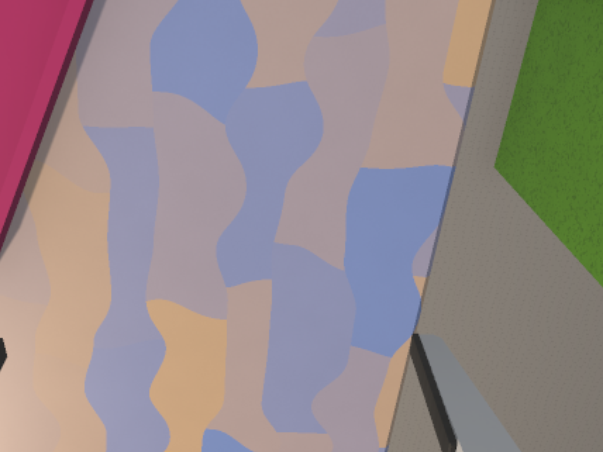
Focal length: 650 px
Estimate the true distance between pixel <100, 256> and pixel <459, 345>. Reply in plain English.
My estimate is 96.5 cm.
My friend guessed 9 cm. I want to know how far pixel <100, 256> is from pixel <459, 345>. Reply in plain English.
About 96.5 cm, straight-line.
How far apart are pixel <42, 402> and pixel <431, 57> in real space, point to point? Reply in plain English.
Straight line: 19.9 cm.
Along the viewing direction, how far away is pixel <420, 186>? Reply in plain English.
I'd estimate 22.5 cm.
